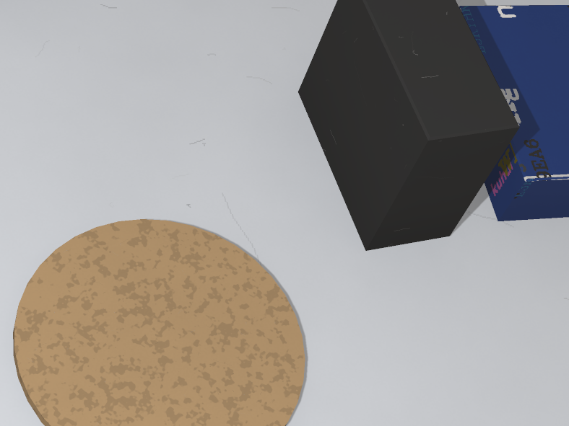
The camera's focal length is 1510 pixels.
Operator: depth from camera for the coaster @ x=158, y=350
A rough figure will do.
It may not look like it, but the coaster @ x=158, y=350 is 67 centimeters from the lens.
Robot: 67 centimeters
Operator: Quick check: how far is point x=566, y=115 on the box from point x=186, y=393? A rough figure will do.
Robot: 25 centimeters
